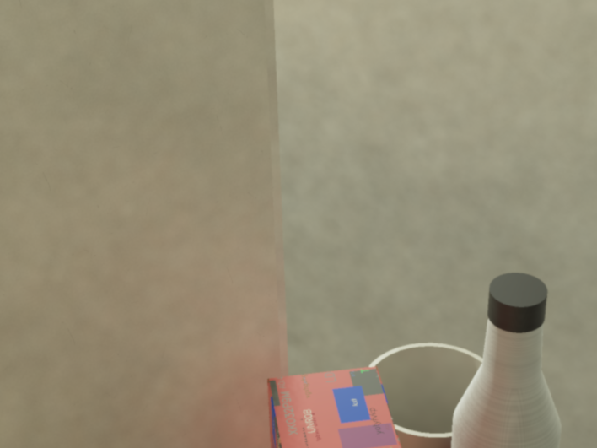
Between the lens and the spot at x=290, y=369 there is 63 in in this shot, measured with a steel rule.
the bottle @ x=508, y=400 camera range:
32 in
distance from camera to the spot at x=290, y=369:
63 in
